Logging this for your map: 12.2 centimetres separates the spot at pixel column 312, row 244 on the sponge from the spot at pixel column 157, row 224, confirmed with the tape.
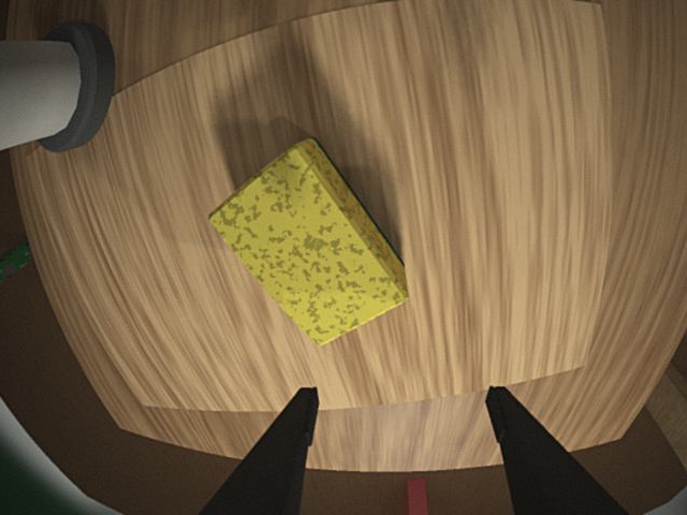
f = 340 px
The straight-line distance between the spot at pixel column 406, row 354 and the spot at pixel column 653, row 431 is 268.6 centimetres.
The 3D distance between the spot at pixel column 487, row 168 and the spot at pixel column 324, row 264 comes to 10 centimetres.
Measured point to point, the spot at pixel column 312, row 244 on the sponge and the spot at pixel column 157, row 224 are 12.2 centimetres apart.
